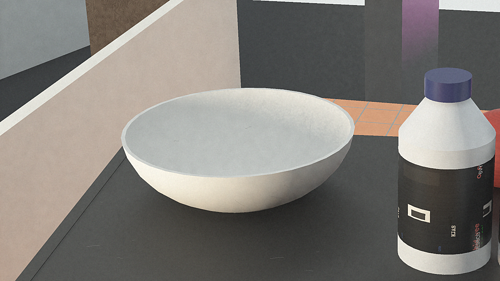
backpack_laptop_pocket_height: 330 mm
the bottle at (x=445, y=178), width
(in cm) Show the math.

Distance from the camera ~ 72.6 cm
Opposite edges: (398, 170), (494, 172)
Size in the image = sqrt((494 - 398)**2 + (172 - 170)**2) = 96 px
Focal length ~ 1120 px
Physical size = distance from the camera * size in the image / focal length = 72.6 * 96 / 1120 = 6.2 cm
